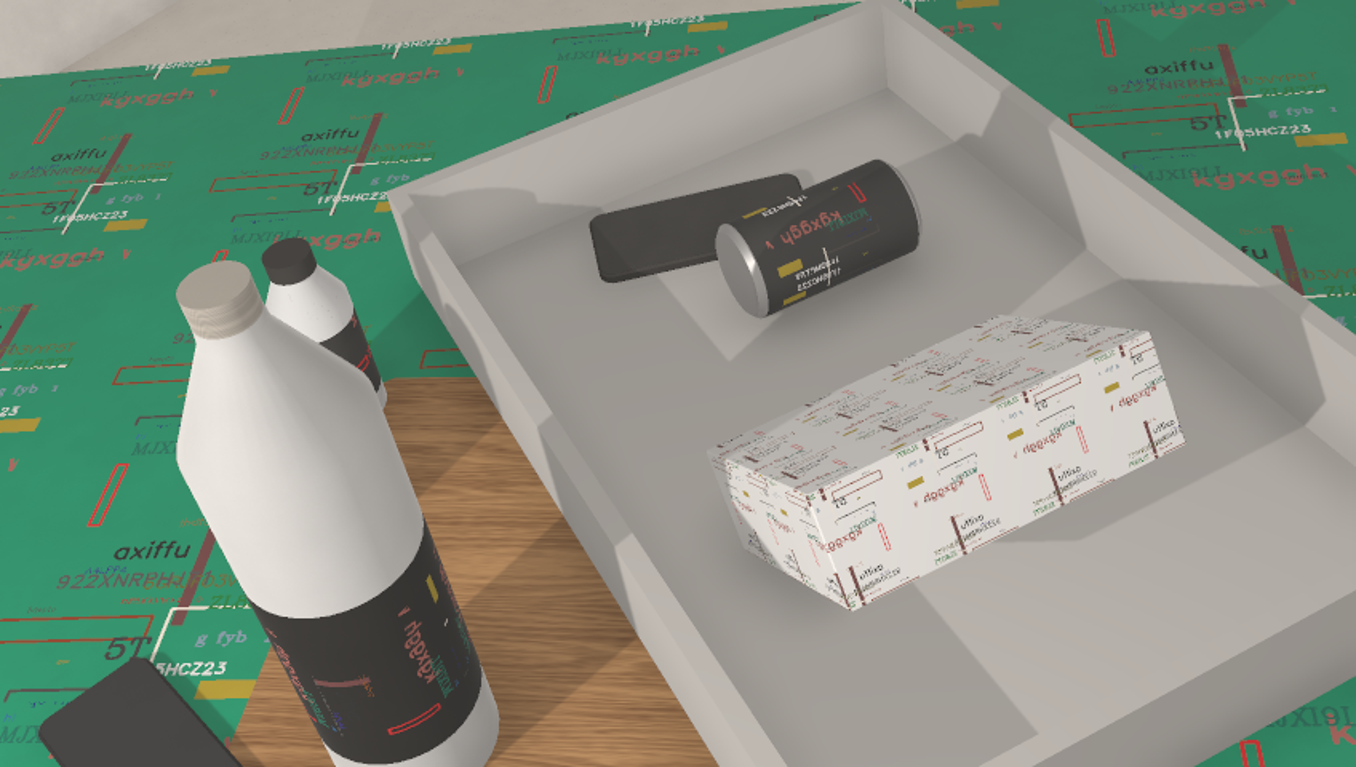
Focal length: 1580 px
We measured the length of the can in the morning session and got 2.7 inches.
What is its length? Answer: 2.7 inches.
